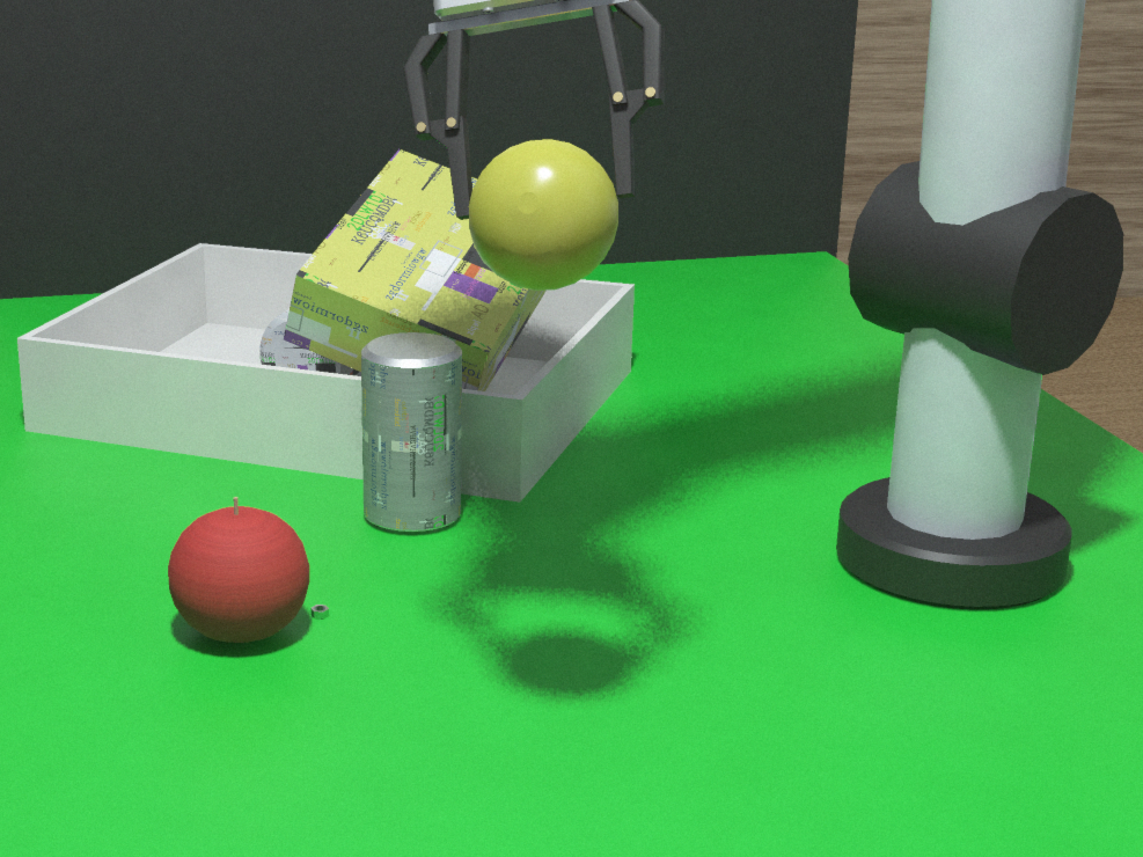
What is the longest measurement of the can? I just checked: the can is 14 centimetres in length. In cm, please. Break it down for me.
Actual size = 14.0 cm (from the question)
So the length is 14.0 cm.
